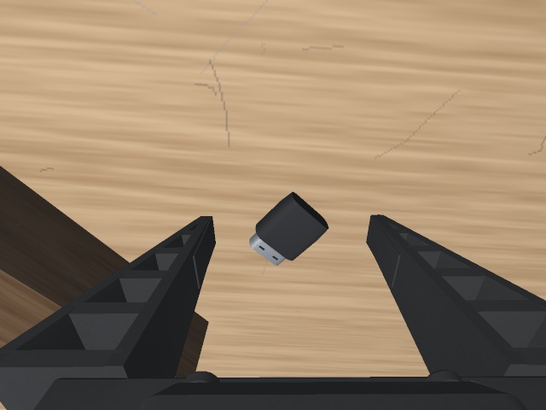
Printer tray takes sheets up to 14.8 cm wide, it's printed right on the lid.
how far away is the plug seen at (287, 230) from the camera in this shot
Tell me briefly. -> Roughly 10.3 cm.
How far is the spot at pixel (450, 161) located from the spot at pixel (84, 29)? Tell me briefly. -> Close to 13.4 cm.
